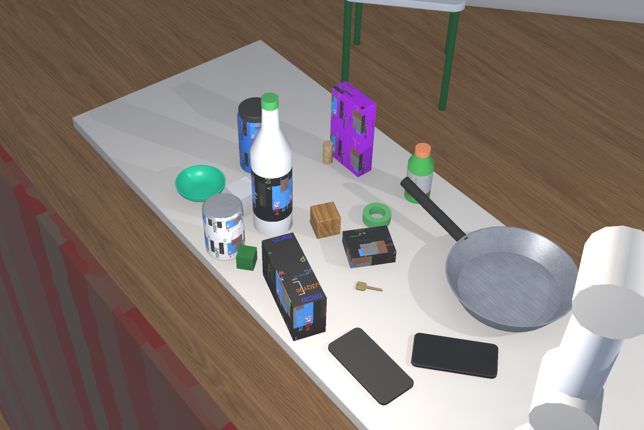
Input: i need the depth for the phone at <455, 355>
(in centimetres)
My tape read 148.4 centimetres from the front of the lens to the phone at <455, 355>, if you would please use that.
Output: 148.4 centimetres
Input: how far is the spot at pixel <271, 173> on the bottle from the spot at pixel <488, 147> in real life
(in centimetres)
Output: approx. 179.9 centimetres
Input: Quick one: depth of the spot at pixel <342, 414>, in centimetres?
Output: approx. 240 centimetres
